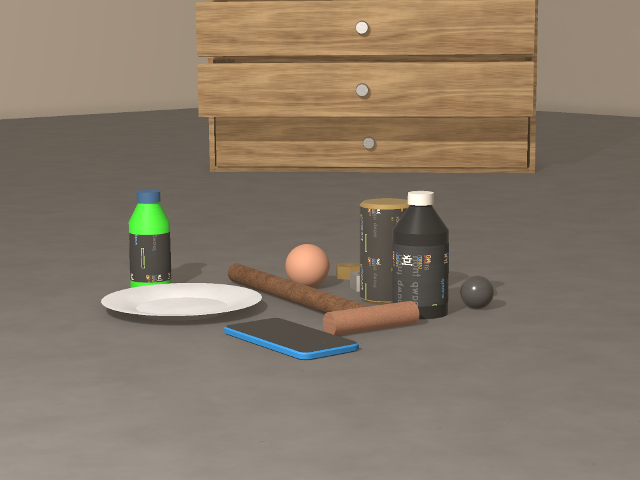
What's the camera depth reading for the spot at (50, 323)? Around 1.53 meters.
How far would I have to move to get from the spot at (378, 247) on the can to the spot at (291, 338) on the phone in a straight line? Around 0.24 meters.
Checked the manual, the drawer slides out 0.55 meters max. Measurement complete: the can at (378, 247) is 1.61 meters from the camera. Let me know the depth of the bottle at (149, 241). Around 1.68 meters.
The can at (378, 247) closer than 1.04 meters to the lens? No.
